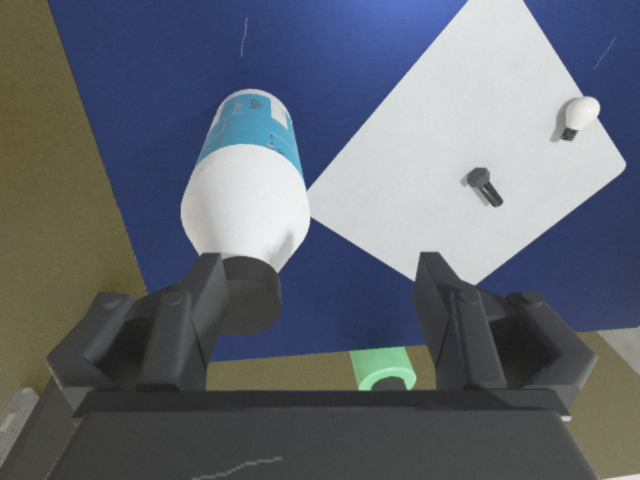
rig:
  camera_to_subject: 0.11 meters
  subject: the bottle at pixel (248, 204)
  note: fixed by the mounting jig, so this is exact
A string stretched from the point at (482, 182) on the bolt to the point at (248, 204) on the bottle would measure 0.2 meters.
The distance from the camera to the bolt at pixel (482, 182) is 0.25 meters.
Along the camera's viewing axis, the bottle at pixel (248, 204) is 0.11 meters out.
